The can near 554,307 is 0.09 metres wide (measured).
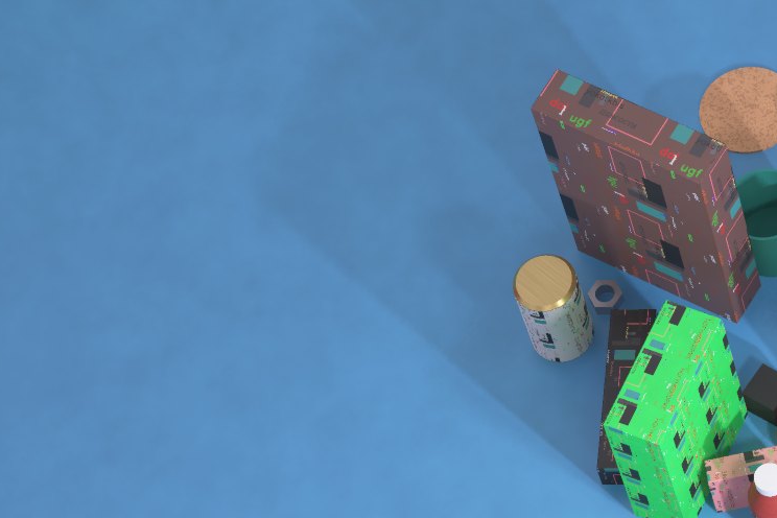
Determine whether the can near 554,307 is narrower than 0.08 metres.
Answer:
no
